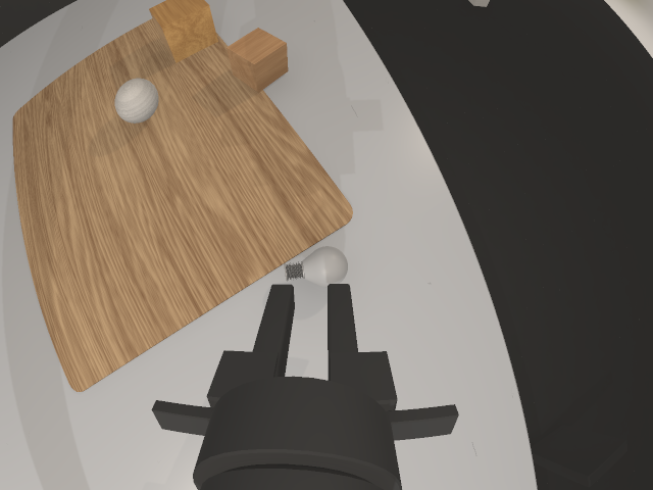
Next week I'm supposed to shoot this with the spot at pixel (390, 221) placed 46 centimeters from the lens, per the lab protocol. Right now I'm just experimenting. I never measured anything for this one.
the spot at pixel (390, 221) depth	24 centimeters
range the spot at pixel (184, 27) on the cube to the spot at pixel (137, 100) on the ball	9 centimeters
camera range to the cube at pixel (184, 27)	23 centimeters
